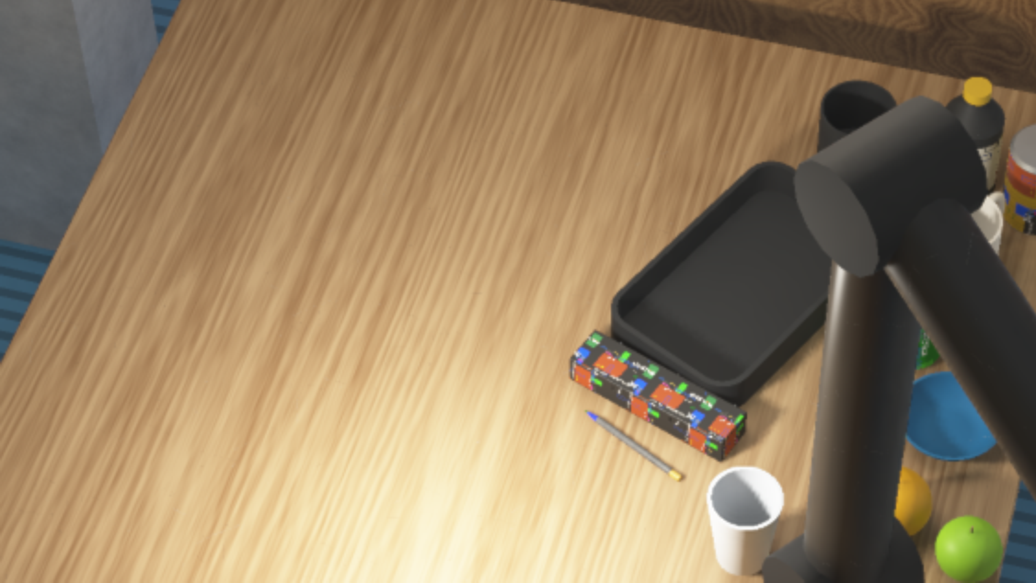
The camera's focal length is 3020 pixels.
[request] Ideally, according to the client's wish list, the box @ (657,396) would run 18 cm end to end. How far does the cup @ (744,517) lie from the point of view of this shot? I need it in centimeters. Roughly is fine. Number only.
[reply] 304
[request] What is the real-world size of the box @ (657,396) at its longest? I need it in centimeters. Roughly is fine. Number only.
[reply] 20
